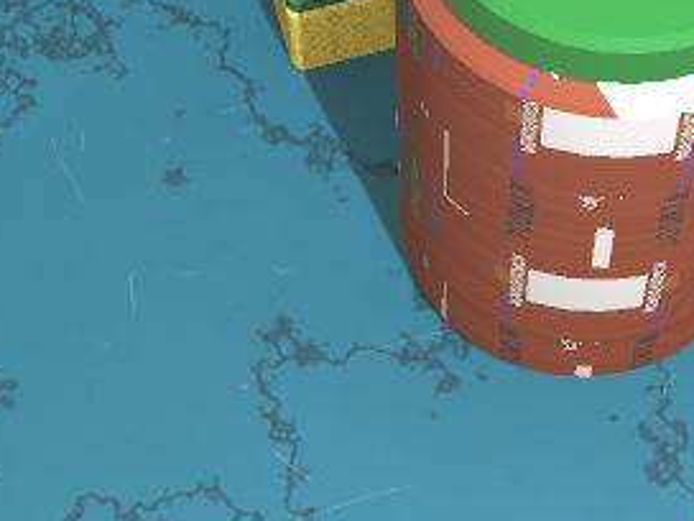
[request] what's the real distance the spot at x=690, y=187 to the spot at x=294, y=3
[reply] Around 0.13 m.
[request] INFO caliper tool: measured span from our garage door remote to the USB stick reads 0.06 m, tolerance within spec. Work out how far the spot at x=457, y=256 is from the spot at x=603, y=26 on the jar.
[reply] Roughly 0.108 m.
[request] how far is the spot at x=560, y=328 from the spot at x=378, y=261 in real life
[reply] 0.06 m or so.
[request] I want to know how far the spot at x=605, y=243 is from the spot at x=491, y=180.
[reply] I'd say 0.028 m.
